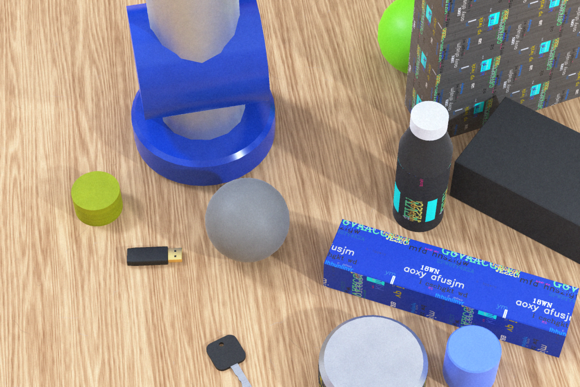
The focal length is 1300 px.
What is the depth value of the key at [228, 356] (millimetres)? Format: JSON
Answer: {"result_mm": 1042}
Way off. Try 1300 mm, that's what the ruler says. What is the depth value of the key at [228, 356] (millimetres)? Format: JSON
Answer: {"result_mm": 1300}
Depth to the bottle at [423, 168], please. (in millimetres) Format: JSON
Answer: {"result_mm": 1301}
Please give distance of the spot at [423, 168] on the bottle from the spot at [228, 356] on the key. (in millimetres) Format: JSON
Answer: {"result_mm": 272}
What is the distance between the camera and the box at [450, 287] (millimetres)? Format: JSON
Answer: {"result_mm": 1298}
